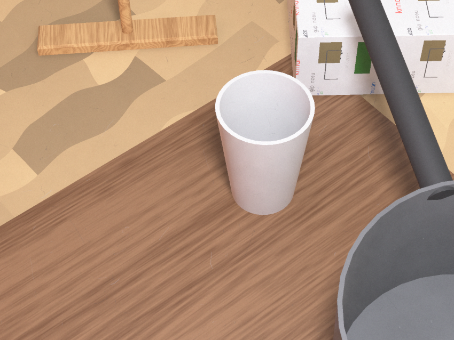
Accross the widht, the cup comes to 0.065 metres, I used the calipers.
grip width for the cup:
0.065 metres
